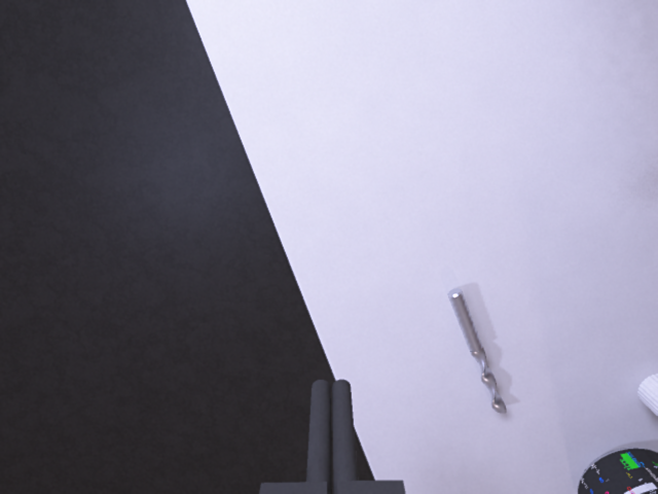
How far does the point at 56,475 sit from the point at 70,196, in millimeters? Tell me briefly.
Around 1030 millimetres, point to point.
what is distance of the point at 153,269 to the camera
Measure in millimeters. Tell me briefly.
About 1227 millimetres from the camera.
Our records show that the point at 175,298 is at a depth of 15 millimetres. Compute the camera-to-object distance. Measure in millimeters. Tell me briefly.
It looks closer to 1258 millimetres, so I'd double-check that 15 millimetres.
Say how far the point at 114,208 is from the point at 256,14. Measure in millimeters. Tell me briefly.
The distance is about 1116 millimetres.
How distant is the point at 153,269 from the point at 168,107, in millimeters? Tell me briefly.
Looks like 459 millimetres.
